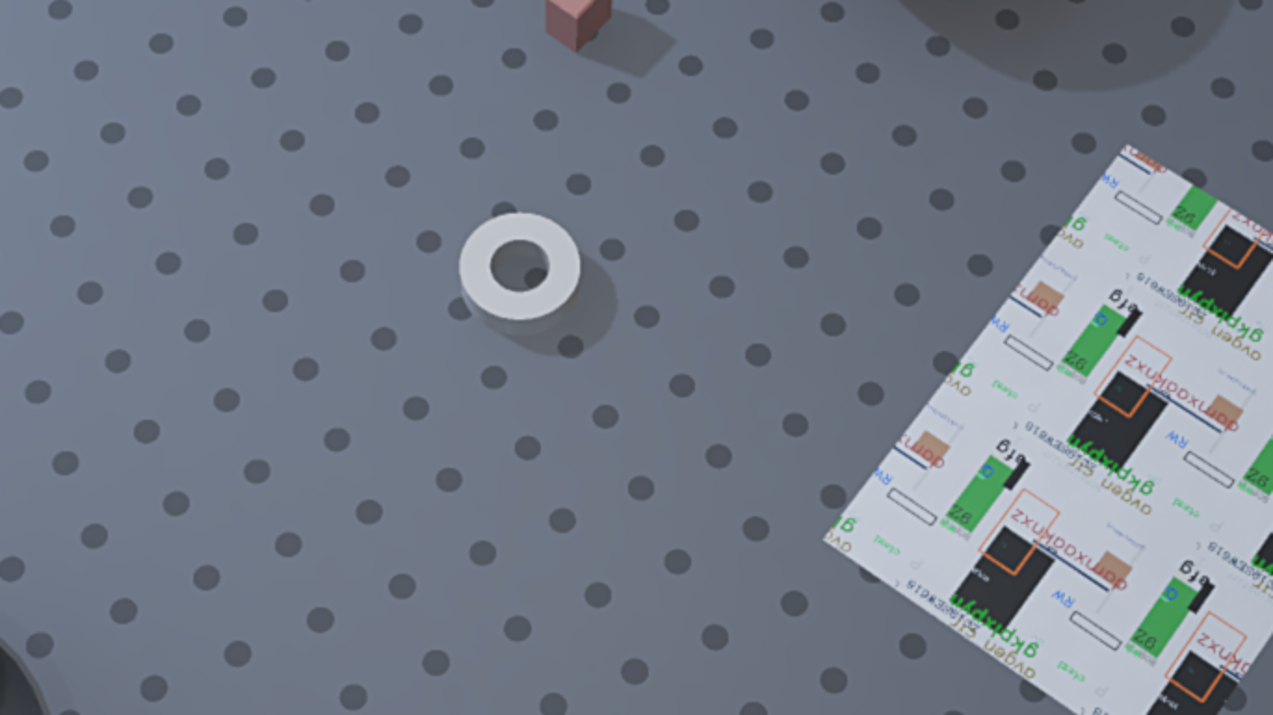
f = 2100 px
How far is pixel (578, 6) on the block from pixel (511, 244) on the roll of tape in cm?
14.4

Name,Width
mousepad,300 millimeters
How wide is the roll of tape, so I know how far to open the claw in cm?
6.2

